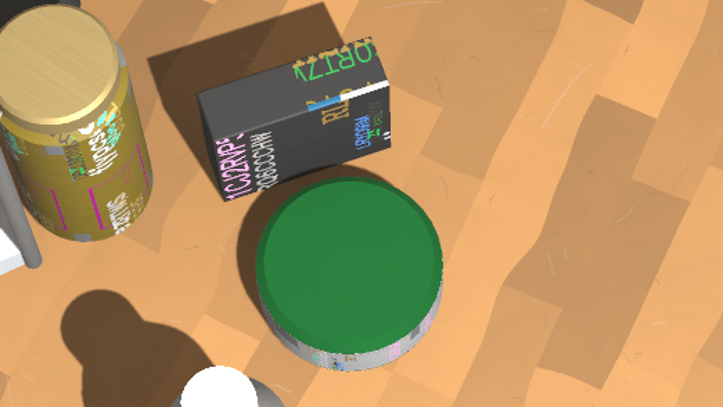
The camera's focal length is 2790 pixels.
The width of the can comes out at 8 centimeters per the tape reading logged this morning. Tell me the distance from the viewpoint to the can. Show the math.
Real size ~ 8.0 cm (as stated)
Endpoints: (256, 273), (442, 273)
Size in pixels = 442 - 256 = 186 px
Distance from the camera = focal length * real size / size in pixels = 2790 * 8.0 / 186 = 120.0 cm
